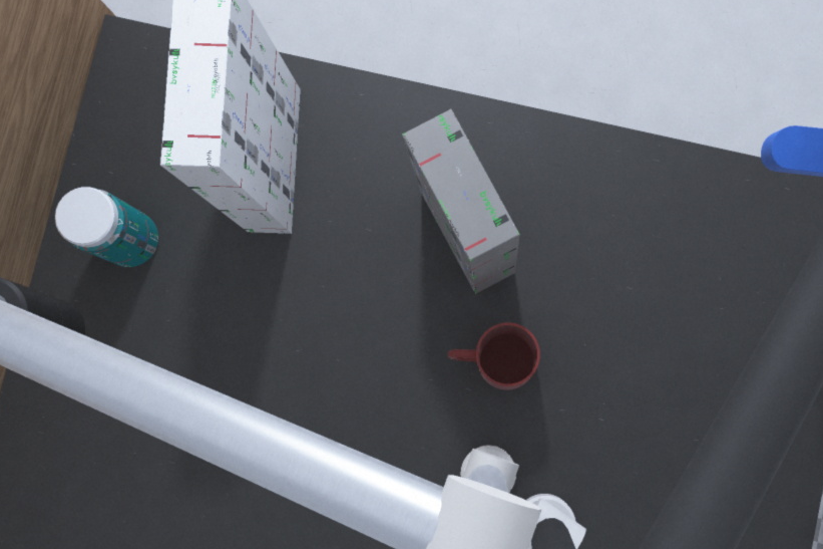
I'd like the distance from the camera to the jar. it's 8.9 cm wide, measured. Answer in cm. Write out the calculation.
True size ~ 8.9 cm (given)
Edge pixels: (93, 254), (120, 199)
Size in pixels = sqrt((120 - 93)**2 + (254 - 199)**2) = 61 px
Focal length ~ 800 px
Distance = focal length * true size / size in pixels = 800 * 8.9 / 61 = 116.7 cm
